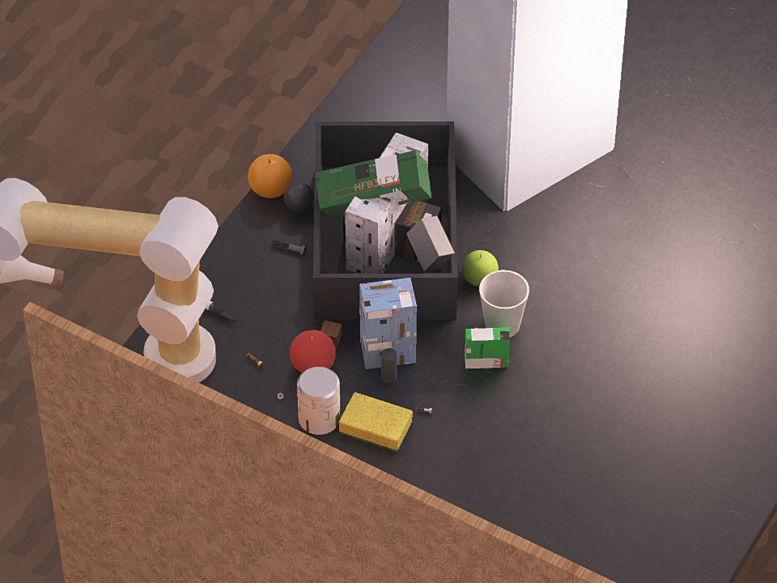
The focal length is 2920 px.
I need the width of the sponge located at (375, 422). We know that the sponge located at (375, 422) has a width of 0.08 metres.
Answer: For the sponge located at (375, 422), the width is 0.08 metres.
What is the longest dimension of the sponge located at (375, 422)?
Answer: The overall length of the sponge located at (375, 422) works out to 0.12 metres.
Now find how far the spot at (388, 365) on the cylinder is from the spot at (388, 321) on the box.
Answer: Measured in 3D, the distance from the spot at (388, 321) on the box to the spot at (388, 365) on the cylinder is 0.09 metres.
